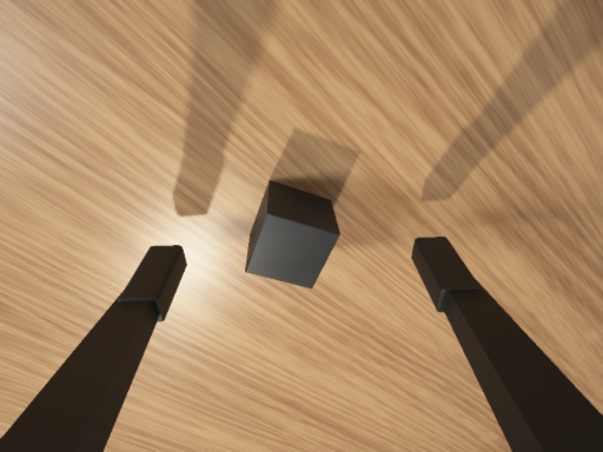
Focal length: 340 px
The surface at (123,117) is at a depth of 94 millimetres.
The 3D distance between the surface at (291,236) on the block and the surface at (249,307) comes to 55 millimetres.
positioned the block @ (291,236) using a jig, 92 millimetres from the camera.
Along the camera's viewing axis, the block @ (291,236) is 92 millimetres out.
